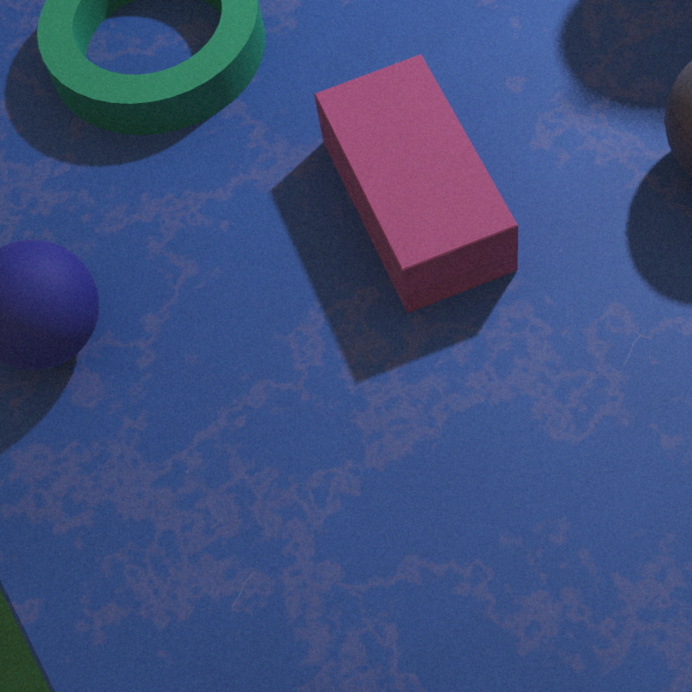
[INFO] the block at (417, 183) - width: 5.8 cm
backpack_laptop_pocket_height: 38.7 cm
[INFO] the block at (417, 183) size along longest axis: 11.2 cm
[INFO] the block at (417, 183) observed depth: 56.9 cm
